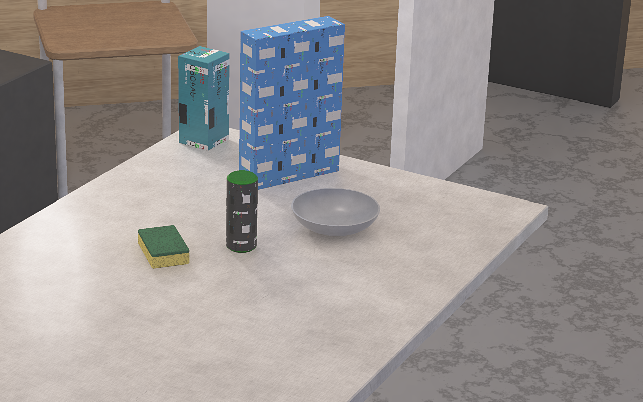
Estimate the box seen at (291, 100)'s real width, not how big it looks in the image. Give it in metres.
Around 0.2 m, I'd say.

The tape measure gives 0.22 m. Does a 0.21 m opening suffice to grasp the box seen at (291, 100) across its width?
no

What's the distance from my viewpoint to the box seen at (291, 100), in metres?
3.22 m from the camera.

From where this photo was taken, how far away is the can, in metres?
It's 2.96 m away.

